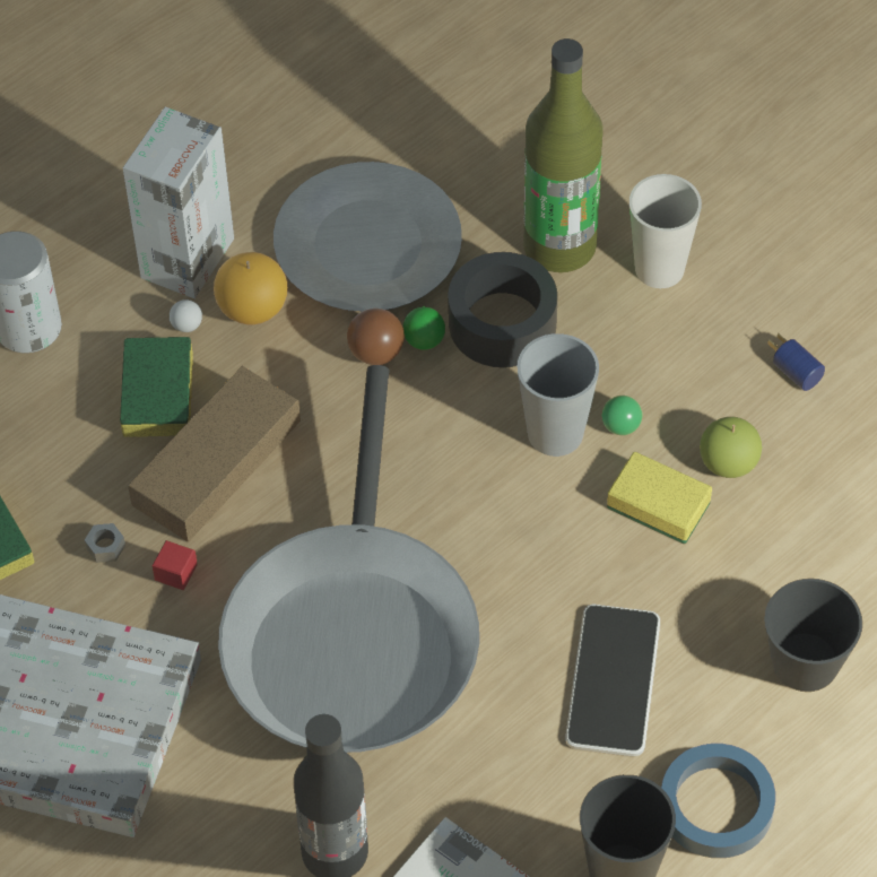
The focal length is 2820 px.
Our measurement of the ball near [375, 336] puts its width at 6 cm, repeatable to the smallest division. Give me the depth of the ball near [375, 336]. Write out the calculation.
Real span ≈ 6.0 cm (from the question)
Endpoints: (347, 336), (402, 336)
Apparent span = 402 - 347 = 55 px
Depth = focal length × real span / apparent span = 2820 × 6.0 / 55 = 307.6 cm
